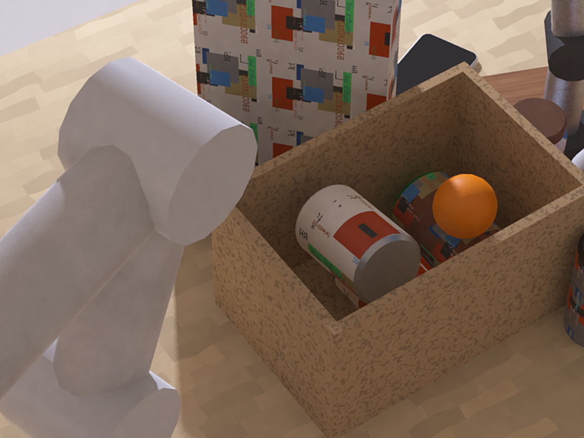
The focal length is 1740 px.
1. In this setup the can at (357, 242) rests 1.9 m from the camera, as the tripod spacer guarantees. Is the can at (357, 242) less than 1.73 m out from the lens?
No.
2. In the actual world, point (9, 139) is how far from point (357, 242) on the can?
0.58 m.
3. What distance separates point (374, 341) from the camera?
1.87 m.
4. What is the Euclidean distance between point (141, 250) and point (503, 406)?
0.59 m.
